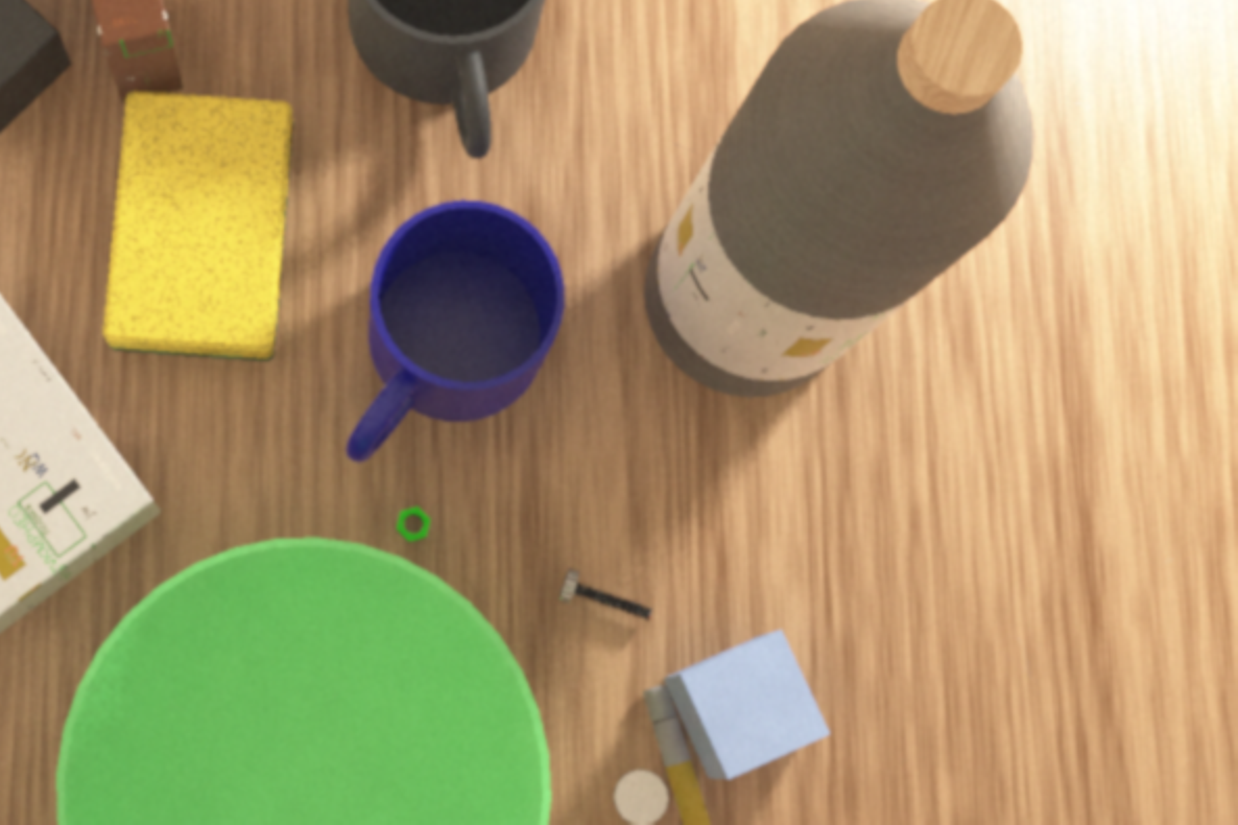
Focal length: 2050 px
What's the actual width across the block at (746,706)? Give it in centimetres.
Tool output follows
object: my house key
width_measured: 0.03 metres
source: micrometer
approximately 4.8 cm
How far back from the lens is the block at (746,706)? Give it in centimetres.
approximately 78.5 cm
